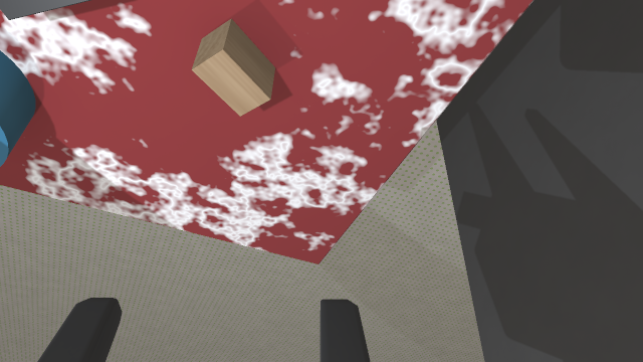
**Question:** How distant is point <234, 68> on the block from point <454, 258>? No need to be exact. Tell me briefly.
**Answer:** Roughly 203 centimeters.

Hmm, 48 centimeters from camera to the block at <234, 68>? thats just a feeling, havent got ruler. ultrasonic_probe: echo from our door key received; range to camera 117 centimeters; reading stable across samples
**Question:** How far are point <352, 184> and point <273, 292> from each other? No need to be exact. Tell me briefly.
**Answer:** Around 209 centimeters, point to point.

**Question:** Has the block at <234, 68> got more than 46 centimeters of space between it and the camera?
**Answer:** No.

